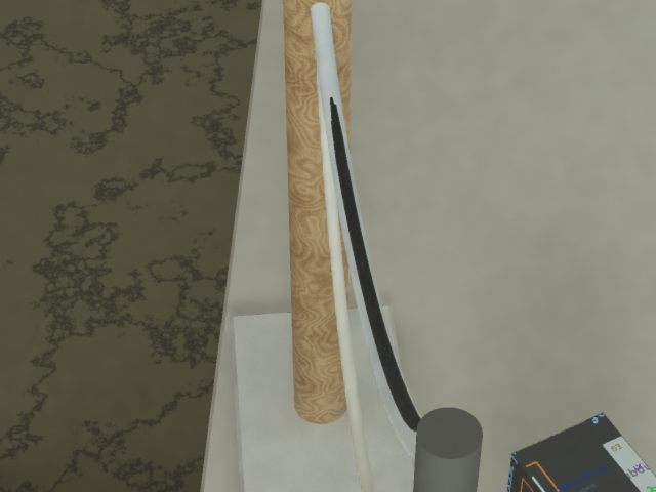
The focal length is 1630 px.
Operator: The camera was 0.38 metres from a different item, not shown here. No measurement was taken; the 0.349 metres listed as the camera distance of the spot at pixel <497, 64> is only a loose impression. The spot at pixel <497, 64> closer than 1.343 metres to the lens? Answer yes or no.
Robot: Yes
